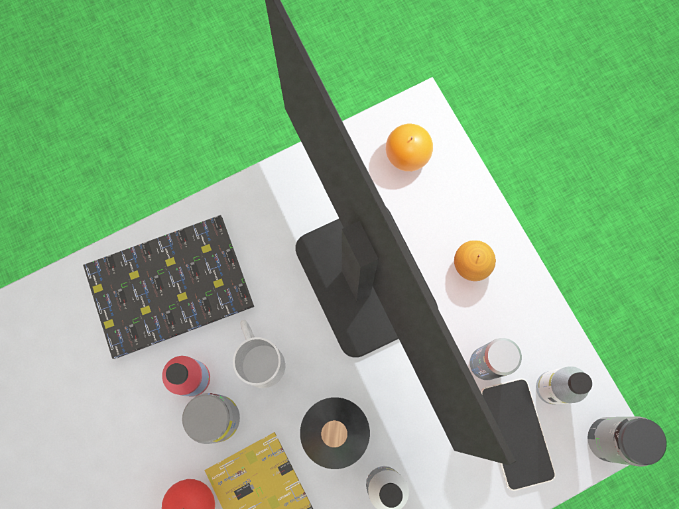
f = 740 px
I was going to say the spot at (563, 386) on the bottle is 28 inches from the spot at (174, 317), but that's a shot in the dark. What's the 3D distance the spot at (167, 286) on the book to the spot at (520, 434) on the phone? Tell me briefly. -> About 23.8 inches apart.
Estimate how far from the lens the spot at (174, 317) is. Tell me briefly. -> About 46.6 inches from the camera.
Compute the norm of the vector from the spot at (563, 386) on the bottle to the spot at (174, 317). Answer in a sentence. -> The distance is about 23.7 inches.
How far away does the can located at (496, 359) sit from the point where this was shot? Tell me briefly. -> Depth: 41.2 inches.
